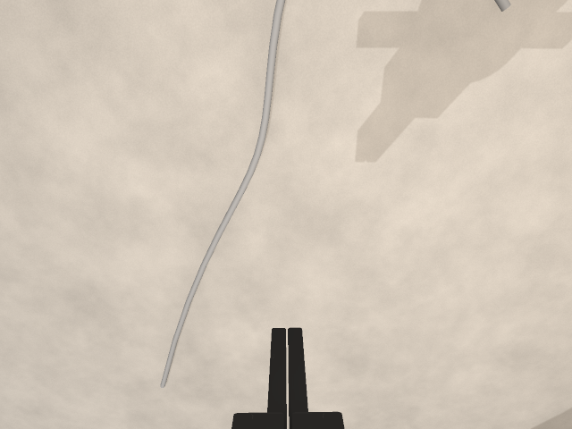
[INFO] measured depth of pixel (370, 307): 26.2cm
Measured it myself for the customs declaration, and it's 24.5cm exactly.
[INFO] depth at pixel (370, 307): 24.5cm
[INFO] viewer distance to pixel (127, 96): 18.1cm
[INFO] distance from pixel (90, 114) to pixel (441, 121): 22.6cm
